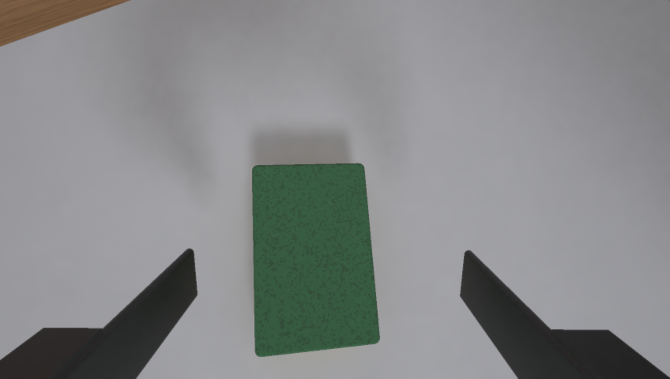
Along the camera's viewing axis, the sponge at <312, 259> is 16 cm out.
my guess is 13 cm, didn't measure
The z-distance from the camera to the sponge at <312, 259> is 16 cm.
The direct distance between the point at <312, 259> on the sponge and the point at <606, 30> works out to 28 cm.
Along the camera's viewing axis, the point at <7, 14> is 108 cm out.
